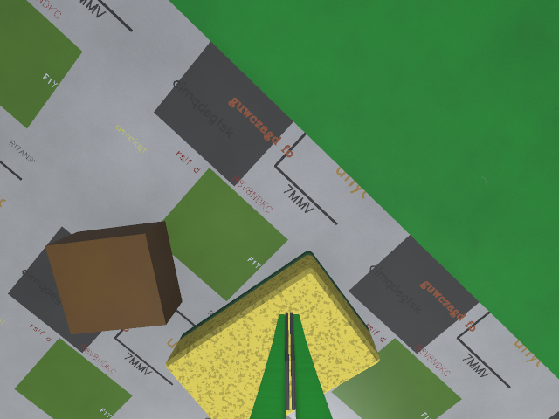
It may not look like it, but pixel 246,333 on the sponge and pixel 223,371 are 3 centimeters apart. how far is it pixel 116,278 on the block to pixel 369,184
16.3 centimeters
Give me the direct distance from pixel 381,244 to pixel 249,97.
12.4 centimeters
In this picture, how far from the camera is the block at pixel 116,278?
19.8 centimeters
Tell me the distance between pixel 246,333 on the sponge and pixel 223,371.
3 centimeters
